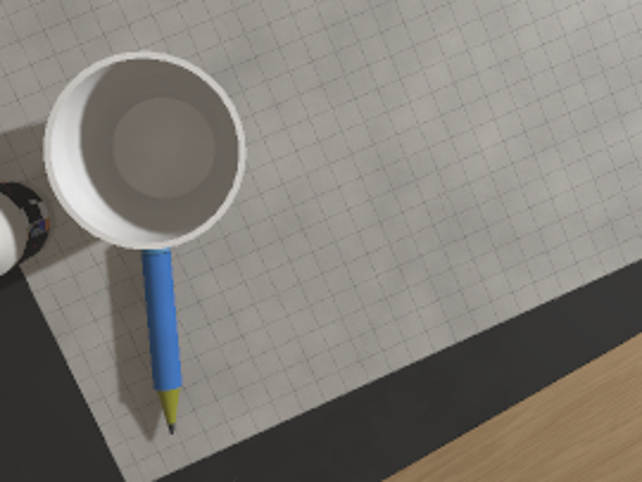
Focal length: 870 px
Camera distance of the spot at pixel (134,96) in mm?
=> 451 mm.
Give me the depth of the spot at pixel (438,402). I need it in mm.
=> It's 512 mm away.
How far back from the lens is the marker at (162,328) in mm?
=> 475 mm, roughly.
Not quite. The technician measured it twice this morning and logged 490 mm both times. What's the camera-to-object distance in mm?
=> The depth is 490 mm.
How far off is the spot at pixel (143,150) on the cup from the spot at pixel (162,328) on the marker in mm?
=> 101 mm
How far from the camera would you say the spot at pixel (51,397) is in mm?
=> That's 505 mm.
